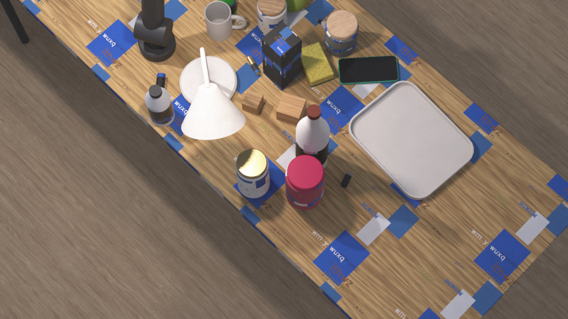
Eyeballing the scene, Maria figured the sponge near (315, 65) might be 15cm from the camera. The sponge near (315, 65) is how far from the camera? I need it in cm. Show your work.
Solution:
True size ≈ 10.1 cm
Edges: (306, 46), (323, 82)
Apparent size = √((323 − 306)² + (82 − 46)²) = 40 px
Focal length ≈ 1060 px
Depth = focal length × true size / apparent size = 1060 × 10.1 / 40 = 267.6 cm
